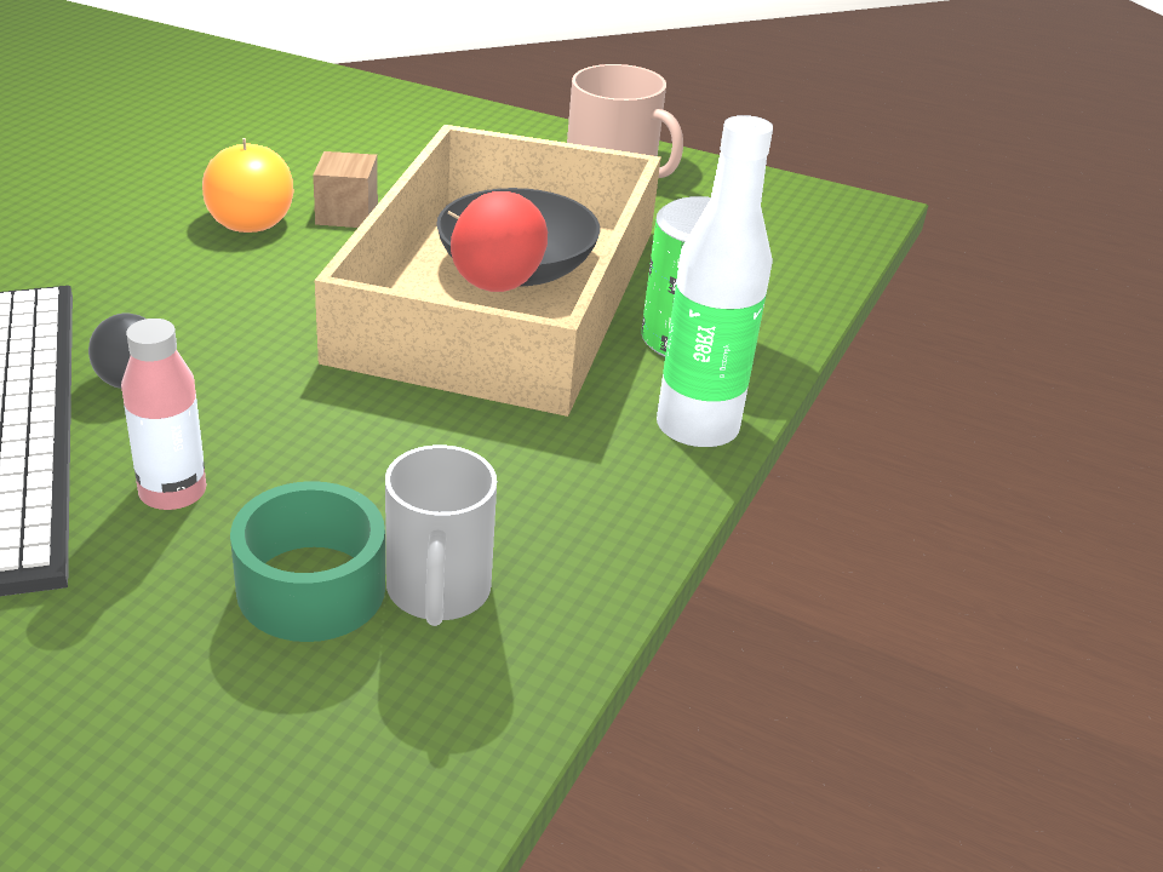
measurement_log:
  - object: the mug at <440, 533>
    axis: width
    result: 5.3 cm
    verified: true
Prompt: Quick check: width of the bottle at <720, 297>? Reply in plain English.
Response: 4.8 cm wide.

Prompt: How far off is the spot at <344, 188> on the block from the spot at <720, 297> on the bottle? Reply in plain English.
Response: 35.8 cm

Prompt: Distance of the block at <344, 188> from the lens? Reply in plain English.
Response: The camera is 97.9 cm from the block at <344, 188>.

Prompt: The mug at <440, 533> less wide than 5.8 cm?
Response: Yes

